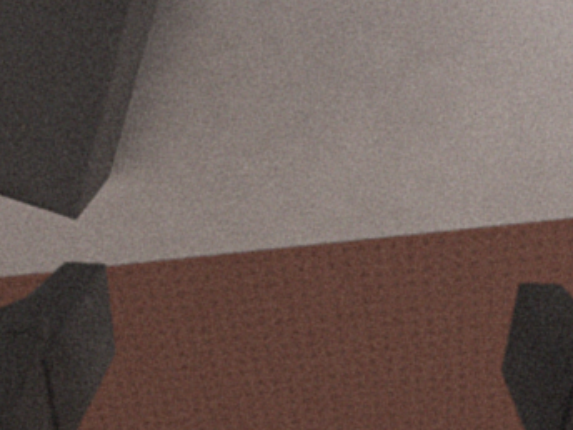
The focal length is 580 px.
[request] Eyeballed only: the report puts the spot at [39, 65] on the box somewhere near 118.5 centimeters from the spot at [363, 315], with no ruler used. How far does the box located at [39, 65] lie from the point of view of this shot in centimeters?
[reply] Around 19.9 centimeters.
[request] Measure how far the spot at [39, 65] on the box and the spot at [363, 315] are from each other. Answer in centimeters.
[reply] Around 111.5 centimeters.
